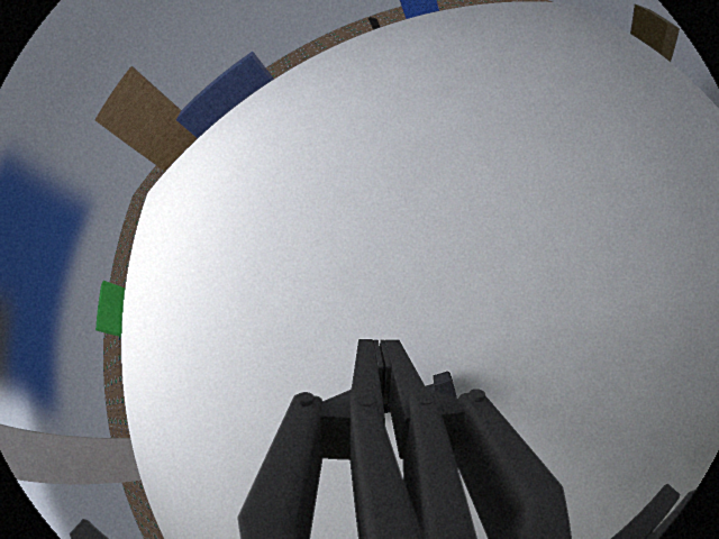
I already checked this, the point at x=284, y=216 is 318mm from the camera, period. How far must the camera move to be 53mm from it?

265mm

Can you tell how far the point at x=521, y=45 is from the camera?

284mm

